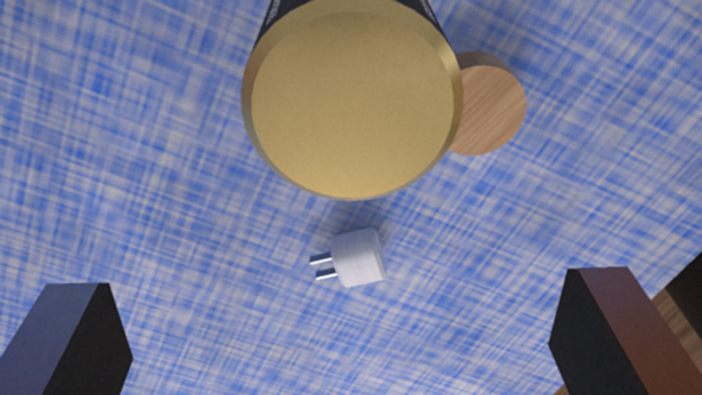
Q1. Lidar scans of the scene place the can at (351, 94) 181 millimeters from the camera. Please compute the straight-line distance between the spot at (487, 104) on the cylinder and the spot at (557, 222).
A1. Roughly 109 millimeters.

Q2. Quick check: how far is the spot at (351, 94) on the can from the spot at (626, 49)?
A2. Roughly 182 millimeters.

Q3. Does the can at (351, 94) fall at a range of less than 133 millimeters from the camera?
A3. No.

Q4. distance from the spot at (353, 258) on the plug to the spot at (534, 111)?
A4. Roughly 130 millimeters.

